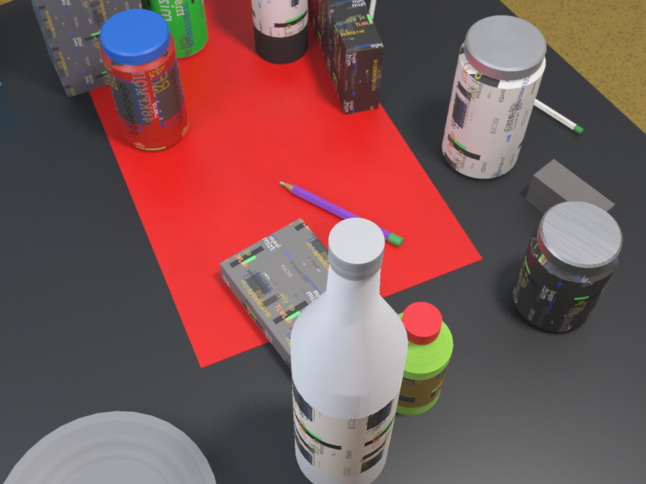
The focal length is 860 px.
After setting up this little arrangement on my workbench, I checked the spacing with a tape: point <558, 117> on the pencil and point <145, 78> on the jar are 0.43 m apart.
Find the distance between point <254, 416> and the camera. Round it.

~0.72 m

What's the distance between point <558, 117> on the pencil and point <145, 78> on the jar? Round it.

0.43 m

